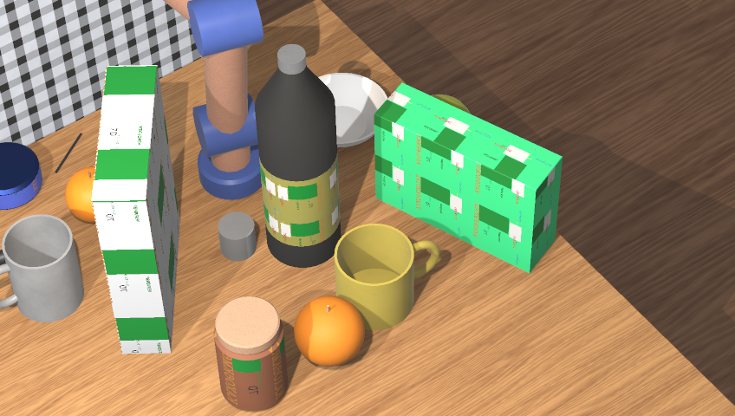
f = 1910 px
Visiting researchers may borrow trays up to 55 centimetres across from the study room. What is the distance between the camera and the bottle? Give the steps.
Physical size ~ 8.5 cm
Opposite edges: (259, 157), (337, 154)
Size in pixels = sqrt((337 - 259)**2 + (157 - 154)**2) = 78 px
Depth = focal length * physical size / size in pixels = 1910 * 8.5 / 78 = 208.1 cm
